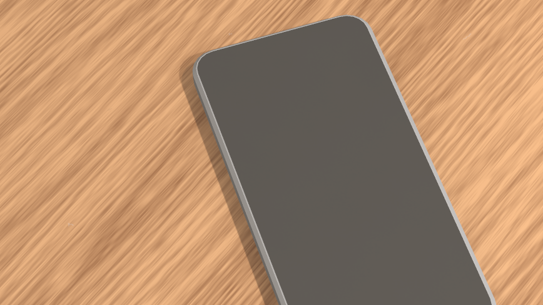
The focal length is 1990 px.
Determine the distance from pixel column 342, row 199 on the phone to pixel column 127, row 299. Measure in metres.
My estimate is 0.089 meters.
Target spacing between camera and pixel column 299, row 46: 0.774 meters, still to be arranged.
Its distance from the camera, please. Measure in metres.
Pixel column 299, row 46 sits about 0.797 meters away.
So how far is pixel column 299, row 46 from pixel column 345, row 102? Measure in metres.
Close to 0.033 meters.
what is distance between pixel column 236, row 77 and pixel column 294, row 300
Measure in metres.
I'd say 0.105 meters.
